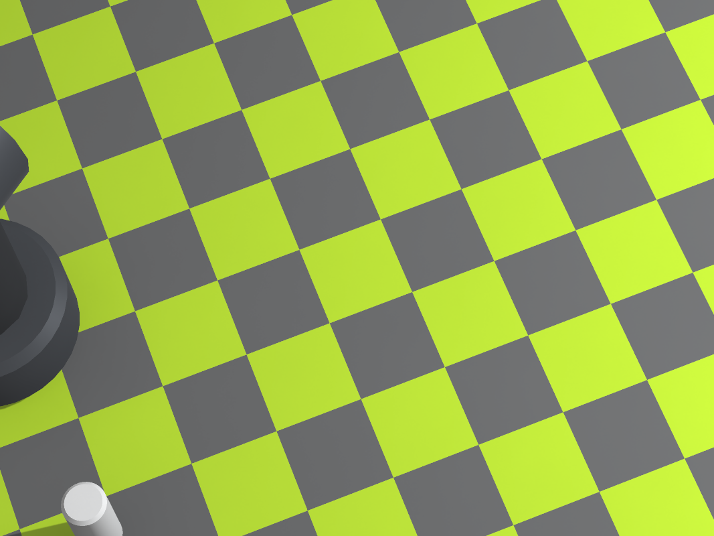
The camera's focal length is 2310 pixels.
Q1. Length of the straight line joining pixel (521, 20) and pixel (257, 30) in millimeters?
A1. 116

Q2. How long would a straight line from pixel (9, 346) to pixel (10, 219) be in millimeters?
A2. 84

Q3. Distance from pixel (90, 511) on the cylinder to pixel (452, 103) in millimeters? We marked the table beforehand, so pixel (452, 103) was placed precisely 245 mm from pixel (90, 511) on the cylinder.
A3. 245

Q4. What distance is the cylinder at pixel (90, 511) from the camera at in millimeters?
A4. 887

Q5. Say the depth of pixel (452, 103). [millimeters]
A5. 998

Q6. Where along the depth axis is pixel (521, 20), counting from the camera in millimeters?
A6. 1013

